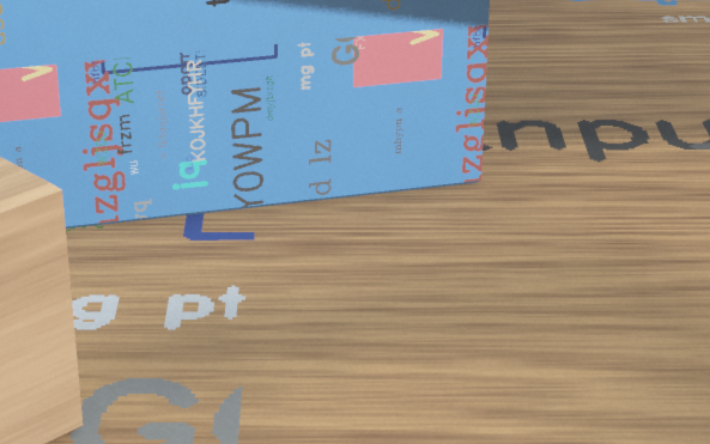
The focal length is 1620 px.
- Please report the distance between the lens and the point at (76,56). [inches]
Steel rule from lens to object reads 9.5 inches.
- 9.5 inches
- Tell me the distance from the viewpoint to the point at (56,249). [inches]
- 7.5 inches
